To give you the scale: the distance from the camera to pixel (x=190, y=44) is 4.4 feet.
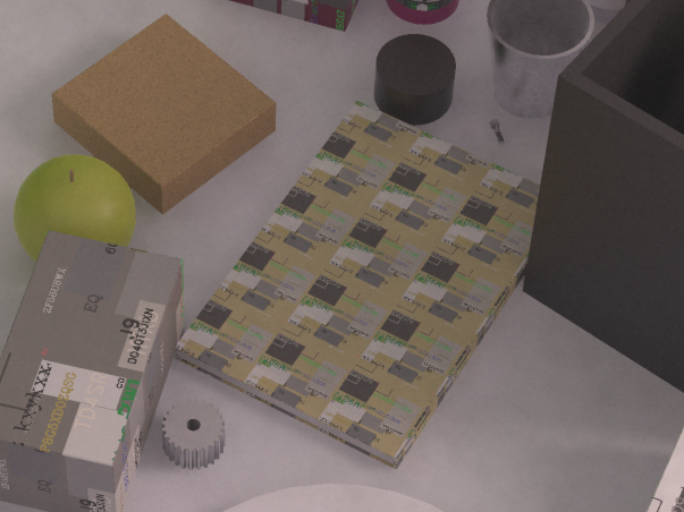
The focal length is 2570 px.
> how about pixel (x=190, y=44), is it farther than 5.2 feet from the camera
no
